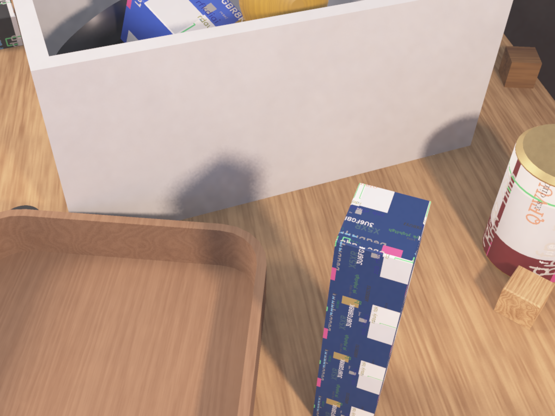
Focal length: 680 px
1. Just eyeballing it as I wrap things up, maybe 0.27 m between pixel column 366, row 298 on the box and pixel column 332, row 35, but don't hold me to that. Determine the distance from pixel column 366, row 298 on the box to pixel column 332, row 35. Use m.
0.237
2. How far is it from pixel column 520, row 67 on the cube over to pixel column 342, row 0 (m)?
0.217
